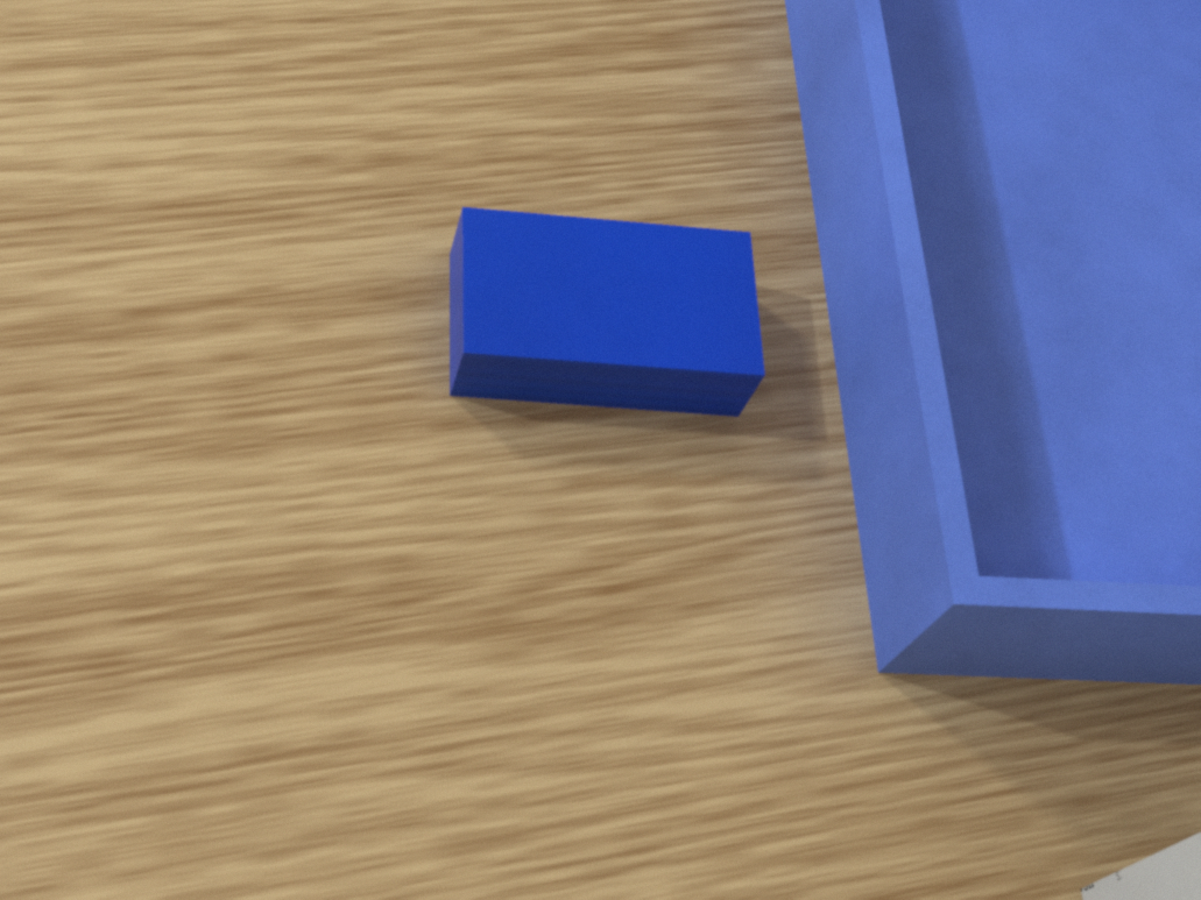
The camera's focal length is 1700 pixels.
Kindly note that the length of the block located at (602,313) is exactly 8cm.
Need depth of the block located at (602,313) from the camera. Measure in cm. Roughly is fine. 43cm
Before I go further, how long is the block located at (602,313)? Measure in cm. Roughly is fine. 8cm
